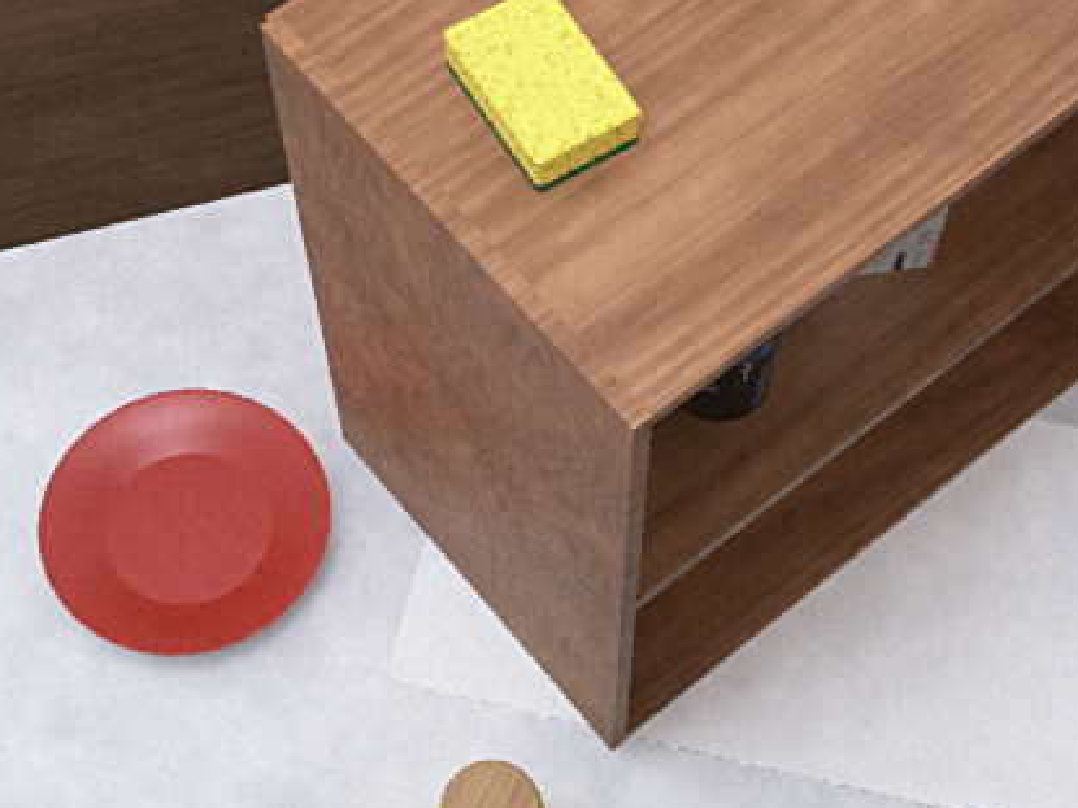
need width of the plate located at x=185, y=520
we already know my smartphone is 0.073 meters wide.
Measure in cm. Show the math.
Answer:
Distance ≈ 155.4 cm
Edges: (40, 522), (328, 522)
Size in pixels = 328 − 40 = 288 px
Focal length ≈ 2190 px
True size = distance × size in pixels / focal length = 155.4 × 288 / 2190 = 20.4 cm
